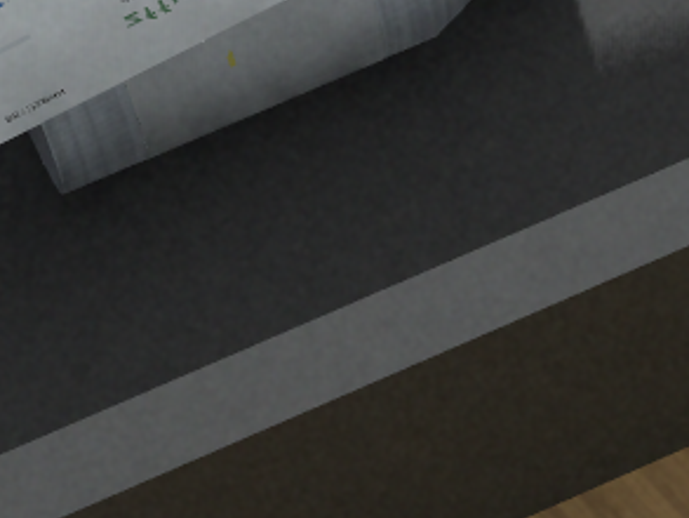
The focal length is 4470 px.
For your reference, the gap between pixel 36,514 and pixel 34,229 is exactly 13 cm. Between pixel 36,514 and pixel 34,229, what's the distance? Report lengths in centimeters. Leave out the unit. 13
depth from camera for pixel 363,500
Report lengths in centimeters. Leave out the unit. 62.5
